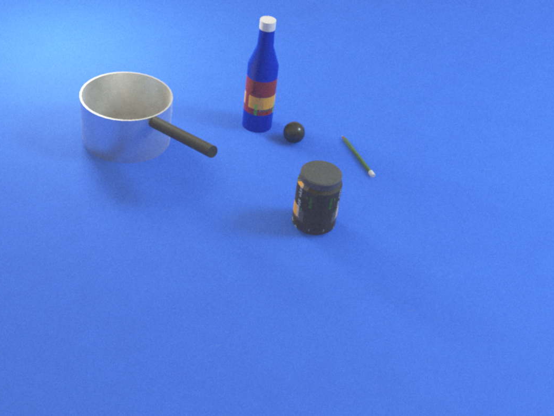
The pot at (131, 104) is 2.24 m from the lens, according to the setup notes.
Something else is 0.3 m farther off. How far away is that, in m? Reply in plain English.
It works out to 2.54 m.
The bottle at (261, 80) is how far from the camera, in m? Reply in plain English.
The range from the camera to the bottle at (261, 80) is 2.16 m.
